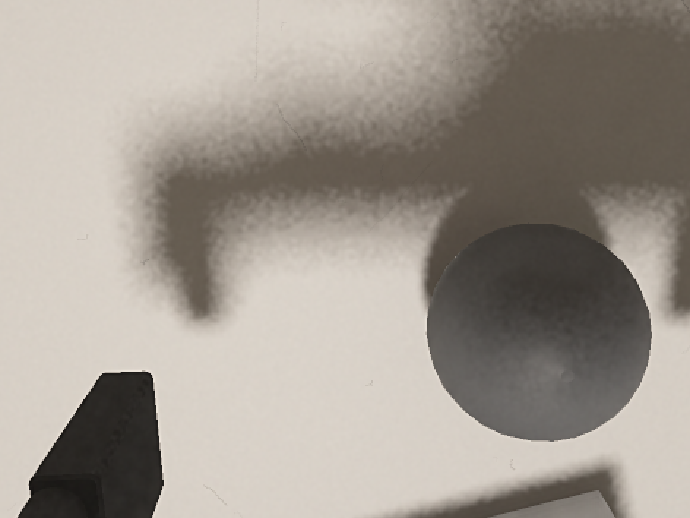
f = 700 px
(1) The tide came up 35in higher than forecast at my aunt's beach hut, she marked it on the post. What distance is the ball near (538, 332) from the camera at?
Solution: 5.1in
